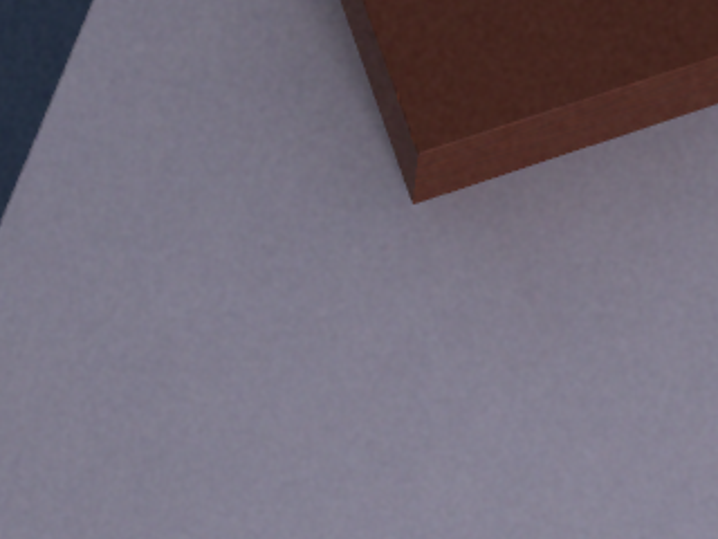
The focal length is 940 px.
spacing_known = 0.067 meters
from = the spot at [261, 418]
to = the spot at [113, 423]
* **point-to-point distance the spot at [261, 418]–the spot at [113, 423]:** 0.067 meters
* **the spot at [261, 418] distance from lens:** 0.437 meters
